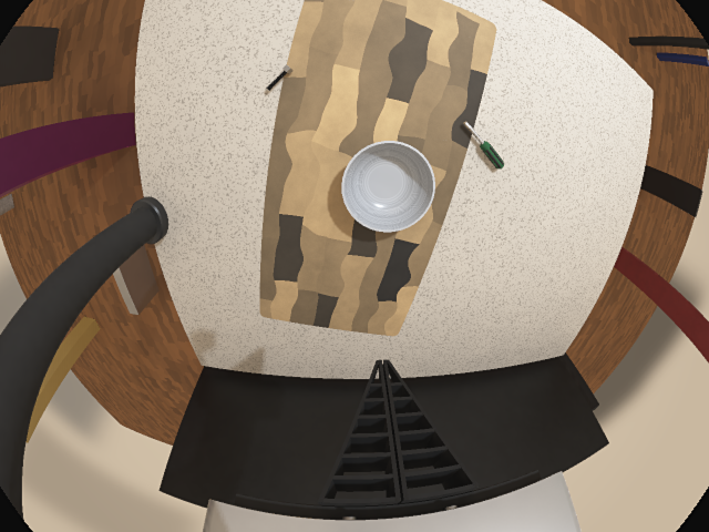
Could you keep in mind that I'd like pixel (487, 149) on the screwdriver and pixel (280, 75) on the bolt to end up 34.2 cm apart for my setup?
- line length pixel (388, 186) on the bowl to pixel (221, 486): 66.3 cm
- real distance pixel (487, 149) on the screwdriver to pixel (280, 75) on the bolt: 32.2 cm
